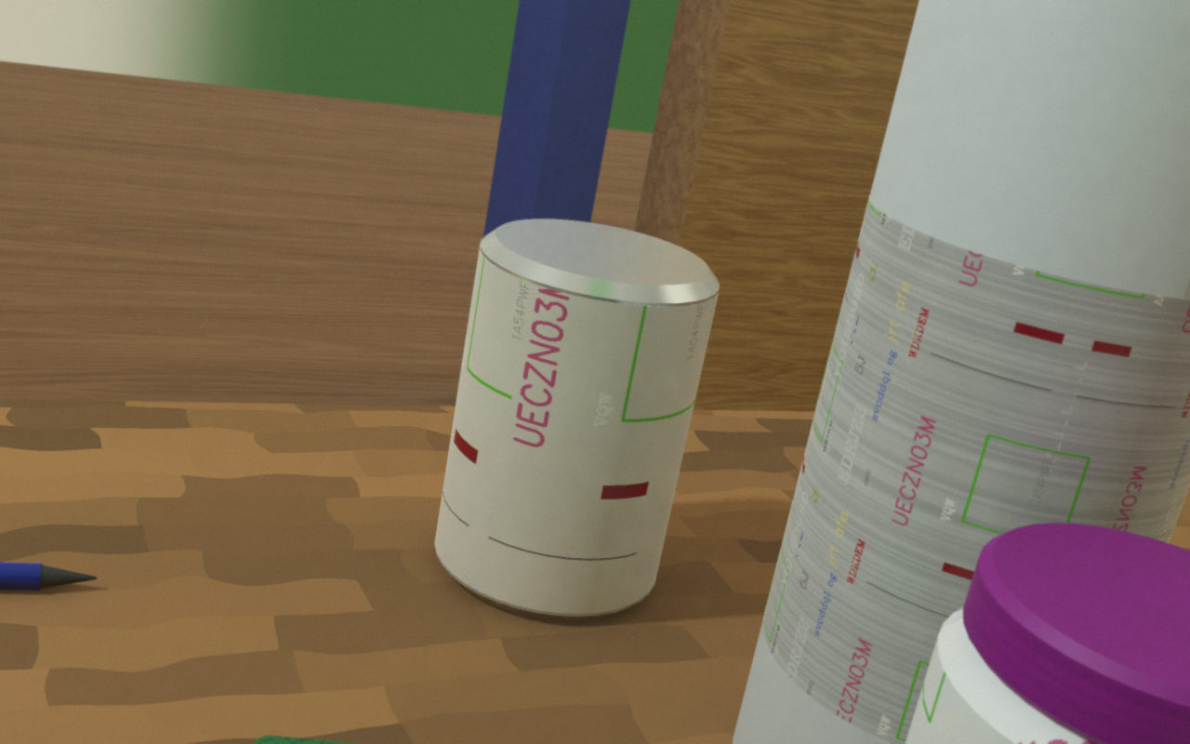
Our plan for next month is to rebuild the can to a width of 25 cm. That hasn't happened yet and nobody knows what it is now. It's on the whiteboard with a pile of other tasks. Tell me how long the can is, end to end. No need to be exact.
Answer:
~13 cm
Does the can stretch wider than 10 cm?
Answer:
No
